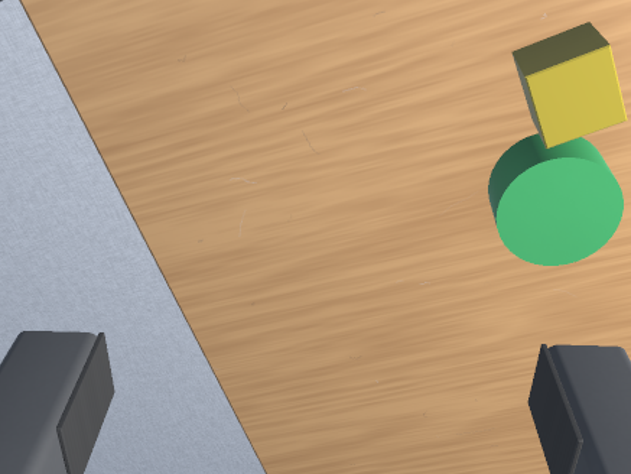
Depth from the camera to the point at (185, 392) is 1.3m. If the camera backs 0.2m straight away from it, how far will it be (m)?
1.5m.

